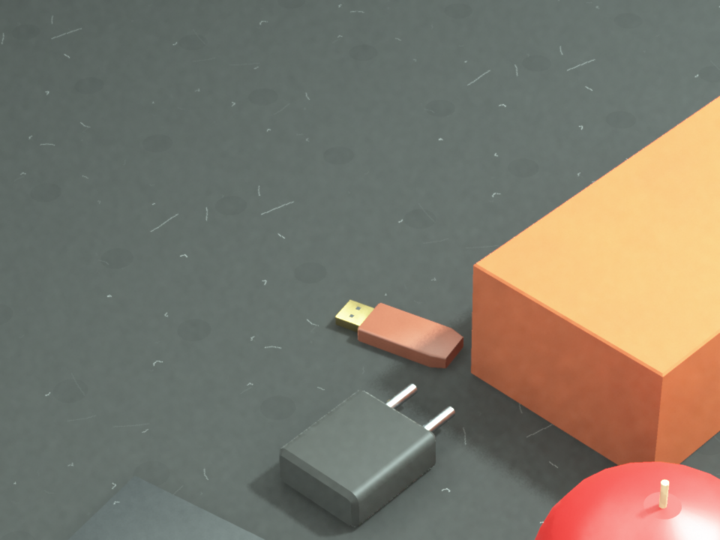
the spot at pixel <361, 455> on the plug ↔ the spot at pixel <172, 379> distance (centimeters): 9.7
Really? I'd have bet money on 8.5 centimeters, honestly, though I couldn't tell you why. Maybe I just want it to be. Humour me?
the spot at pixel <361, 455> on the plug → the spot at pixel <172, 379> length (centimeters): 9.7
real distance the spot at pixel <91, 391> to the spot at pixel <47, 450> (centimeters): 3.5
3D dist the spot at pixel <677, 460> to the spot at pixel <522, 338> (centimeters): 7.3
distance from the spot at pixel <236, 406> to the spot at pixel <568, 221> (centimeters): 14.5
